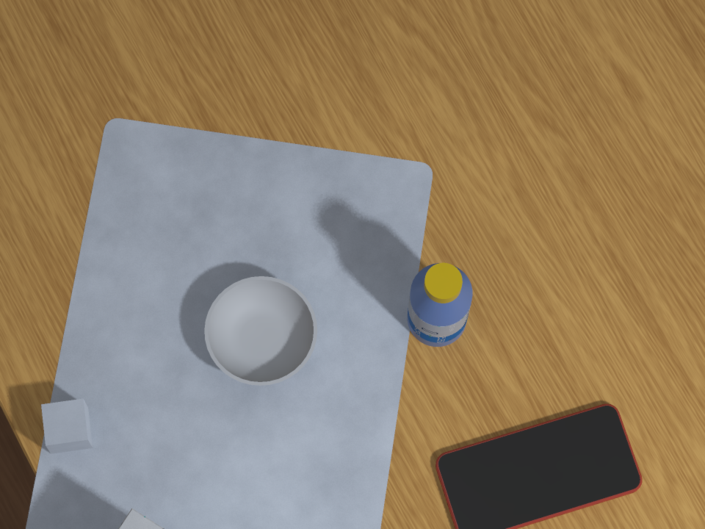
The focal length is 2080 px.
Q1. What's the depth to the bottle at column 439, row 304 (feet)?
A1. 5.4 ft

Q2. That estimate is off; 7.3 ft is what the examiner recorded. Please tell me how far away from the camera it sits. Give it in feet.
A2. 7.3 ft

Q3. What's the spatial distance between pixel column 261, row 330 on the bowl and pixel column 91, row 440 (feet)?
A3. 0.7 ft

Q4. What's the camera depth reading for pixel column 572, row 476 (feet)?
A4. 7.5 ft

